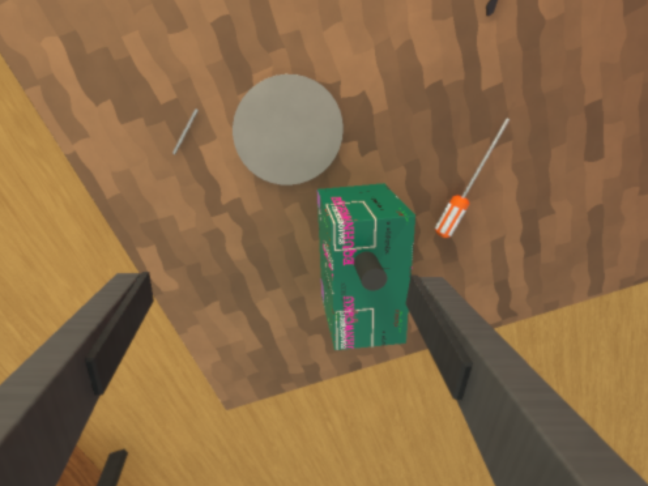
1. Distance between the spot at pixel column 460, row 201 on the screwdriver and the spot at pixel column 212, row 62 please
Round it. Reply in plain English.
Somewhere around 11 inches.
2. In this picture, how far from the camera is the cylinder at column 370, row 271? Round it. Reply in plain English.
11 inches from the camera.
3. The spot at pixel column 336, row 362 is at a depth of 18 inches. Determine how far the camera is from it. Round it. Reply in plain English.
18 inches from the camera.
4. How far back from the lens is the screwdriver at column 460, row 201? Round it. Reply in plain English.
The depth is 14 inches.
